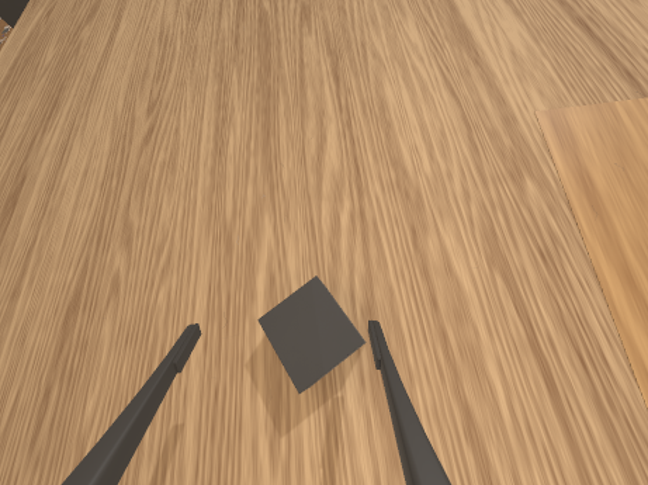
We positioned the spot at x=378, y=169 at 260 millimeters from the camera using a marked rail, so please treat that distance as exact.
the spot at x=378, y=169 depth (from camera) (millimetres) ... 260
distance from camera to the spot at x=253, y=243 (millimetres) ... 256
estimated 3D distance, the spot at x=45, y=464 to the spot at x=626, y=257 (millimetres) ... 474
